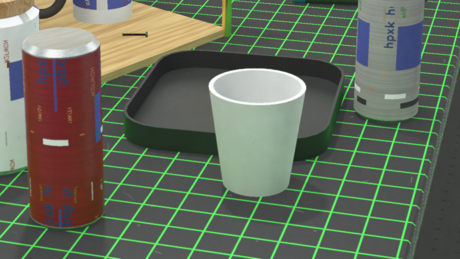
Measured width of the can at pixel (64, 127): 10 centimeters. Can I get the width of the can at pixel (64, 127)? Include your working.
Actual size ≈ 10.0 cm (from the question)
No estimate is needed, so the answer is 10.0 cm.
